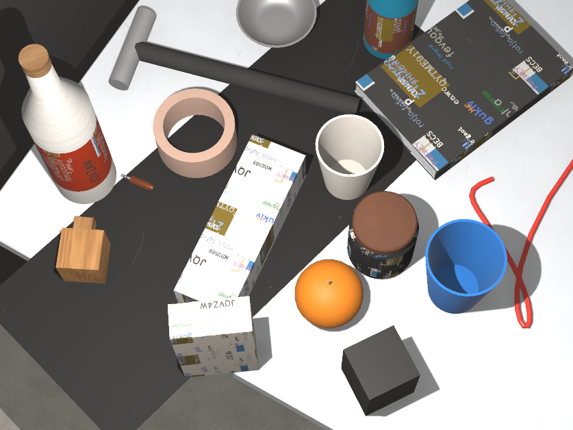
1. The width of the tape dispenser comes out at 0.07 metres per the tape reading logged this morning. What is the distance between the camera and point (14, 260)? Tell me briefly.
Close to 1.98 metres.
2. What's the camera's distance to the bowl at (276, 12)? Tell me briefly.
It's roughly 1.53 metres from the lens.
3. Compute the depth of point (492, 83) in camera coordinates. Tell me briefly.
I'd say 1.46 metres.
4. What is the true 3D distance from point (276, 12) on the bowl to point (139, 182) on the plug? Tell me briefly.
Looks like 0.3 metres.
